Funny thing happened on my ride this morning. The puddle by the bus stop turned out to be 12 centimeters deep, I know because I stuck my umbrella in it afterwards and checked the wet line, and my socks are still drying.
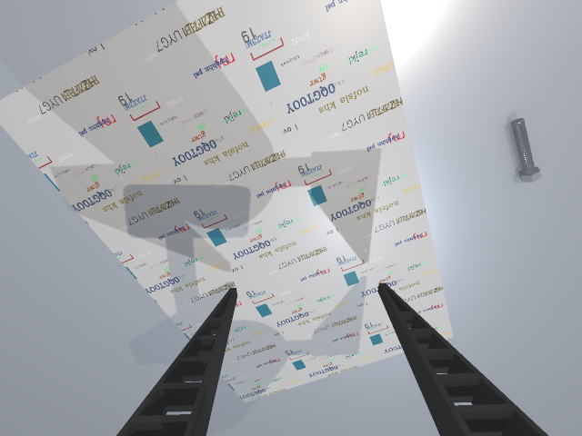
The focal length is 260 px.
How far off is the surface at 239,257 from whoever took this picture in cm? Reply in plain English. Seen from the camera, the surface at 239,257 lies at a depth of 18.5 cm.
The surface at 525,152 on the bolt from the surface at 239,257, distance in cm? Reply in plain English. As the crow flies, the surface at 525,152 on the bolt to the surface at 239,257 is 19.4 cm.
